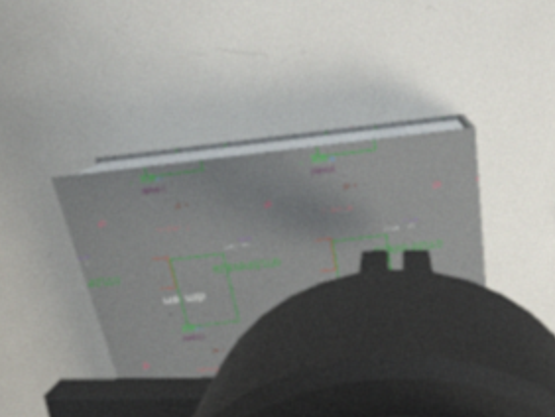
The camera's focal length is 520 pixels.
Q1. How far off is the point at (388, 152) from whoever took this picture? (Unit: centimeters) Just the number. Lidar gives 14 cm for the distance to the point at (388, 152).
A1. 14

